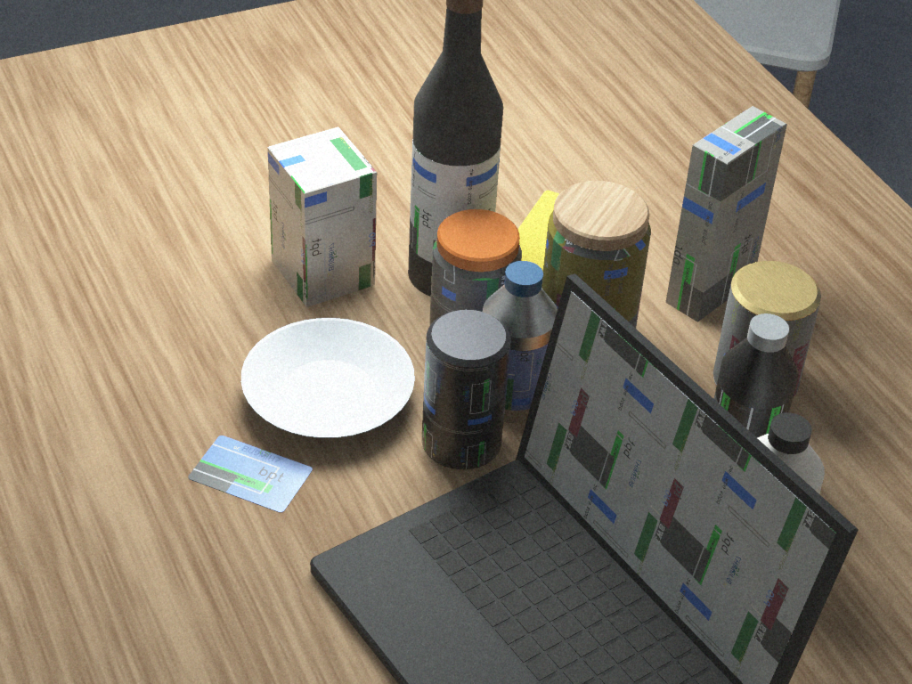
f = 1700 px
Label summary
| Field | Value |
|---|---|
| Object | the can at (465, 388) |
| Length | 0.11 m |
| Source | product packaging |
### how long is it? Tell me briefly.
From what you told me, 0.11 m.

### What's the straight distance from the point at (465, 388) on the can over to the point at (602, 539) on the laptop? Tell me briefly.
I get 0.13 m.

